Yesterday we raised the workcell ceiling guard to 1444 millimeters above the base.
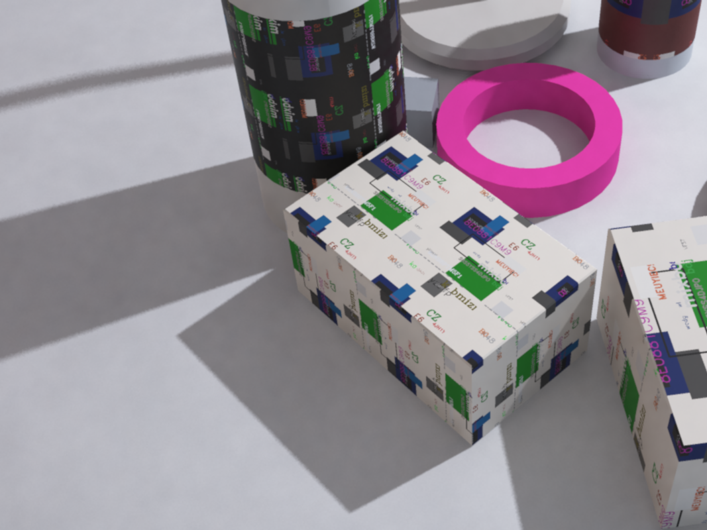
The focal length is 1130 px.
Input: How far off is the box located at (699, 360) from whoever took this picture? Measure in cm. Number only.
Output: 48.2
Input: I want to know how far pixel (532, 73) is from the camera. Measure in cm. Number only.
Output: 68.2
